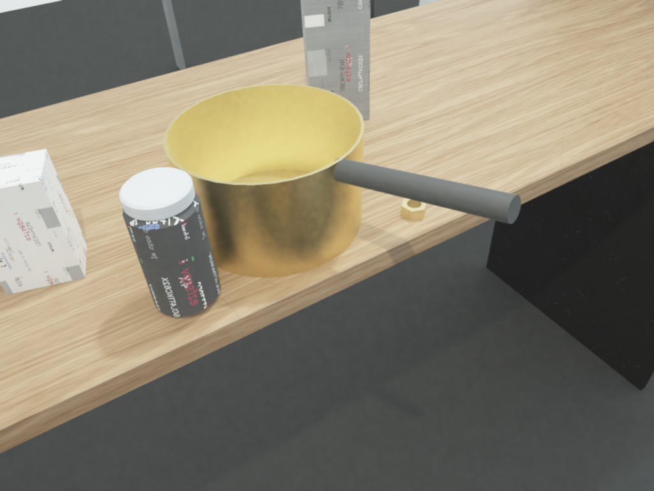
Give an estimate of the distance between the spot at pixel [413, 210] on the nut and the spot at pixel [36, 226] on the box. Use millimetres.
Approximately 377 millimeters.

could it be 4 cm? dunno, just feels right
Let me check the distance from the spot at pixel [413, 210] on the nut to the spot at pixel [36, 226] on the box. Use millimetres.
Looks like 377 millimeters.

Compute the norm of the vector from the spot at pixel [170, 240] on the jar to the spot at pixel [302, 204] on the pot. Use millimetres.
Roughly 121 millimeters.

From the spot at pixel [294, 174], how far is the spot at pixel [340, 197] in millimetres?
About 171 millimeters, straight-line.

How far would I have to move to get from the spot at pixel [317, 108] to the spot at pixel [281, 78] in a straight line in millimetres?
Somewhere around 310 millimeters.

